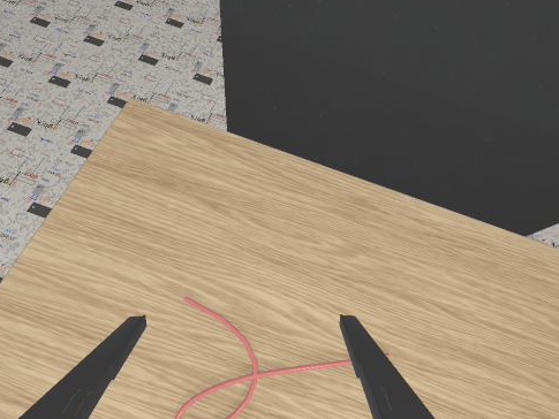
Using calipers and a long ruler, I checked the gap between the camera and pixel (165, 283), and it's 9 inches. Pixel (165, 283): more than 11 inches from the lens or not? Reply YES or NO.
NO
